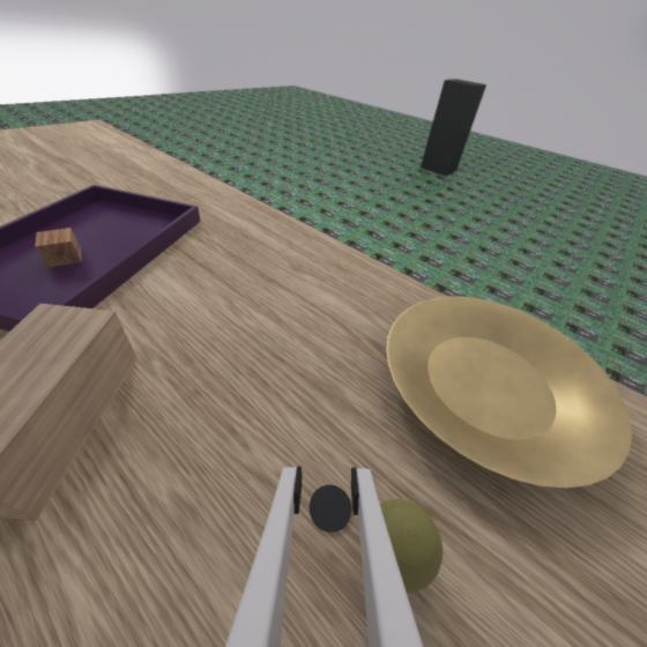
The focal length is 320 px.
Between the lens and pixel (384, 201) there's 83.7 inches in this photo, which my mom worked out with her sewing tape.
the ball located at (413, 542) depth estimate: 5.9 inches
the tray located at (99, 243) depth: 14.5 inches
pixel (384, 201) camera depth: 83.7 inches
